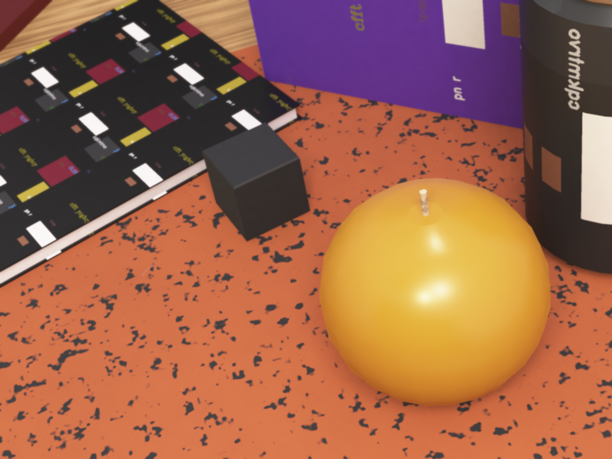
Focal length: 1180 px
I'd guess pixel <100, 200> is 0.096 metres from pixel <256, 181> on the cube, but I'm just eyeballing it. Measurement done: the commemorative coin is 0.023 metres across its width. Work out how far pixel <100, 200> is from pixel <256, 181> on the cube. 0.085 metres
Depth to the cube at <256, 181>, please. 0.506 metres
